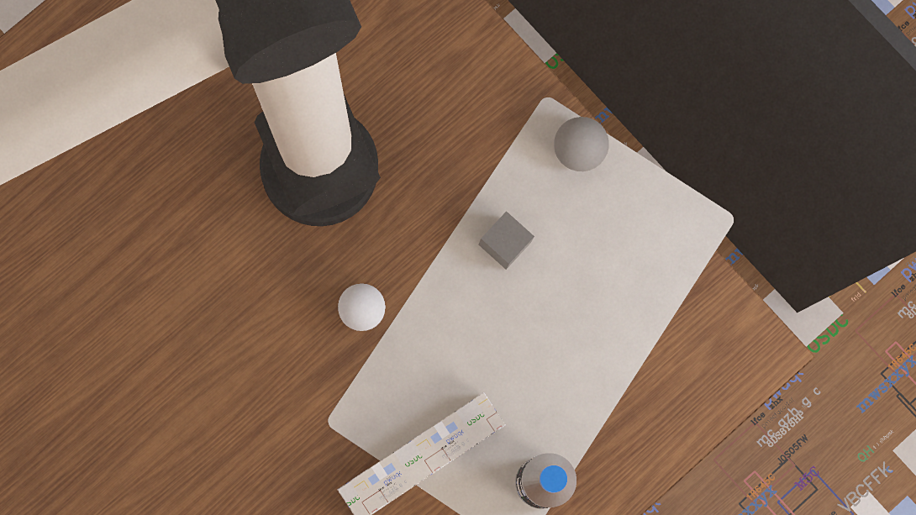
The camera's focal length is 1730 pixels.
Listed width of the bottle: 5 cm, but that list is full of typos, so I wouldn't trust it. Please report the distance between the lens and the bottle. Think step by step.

True size ≈ 6.9 cm
Edges: (517, 490), (574, 472)
Apparent size = √((574 − 517)² + (490 − 472)²) = 60 px
Distance from the camera = focal length × true size ÷ apparent size = 1730 × 6.9 ÷ 60 = 198.9 cm
